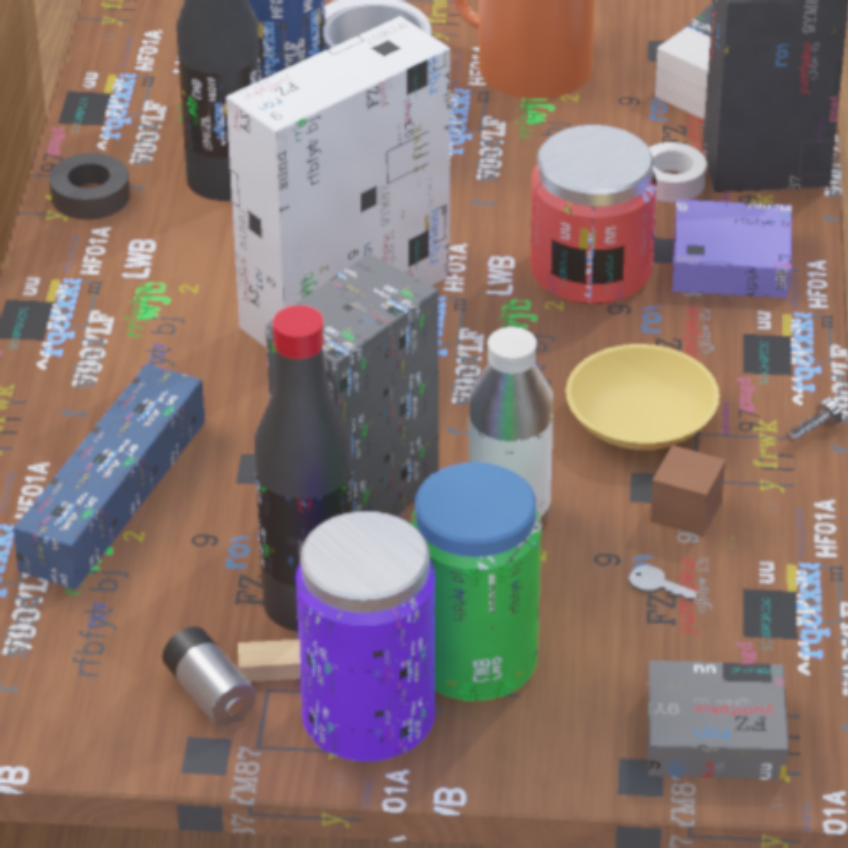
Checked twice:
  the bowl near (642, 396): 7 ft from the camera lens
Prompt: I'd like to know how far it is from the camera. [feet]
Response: 7

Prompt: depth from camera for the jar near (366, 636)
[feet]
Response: 5.9

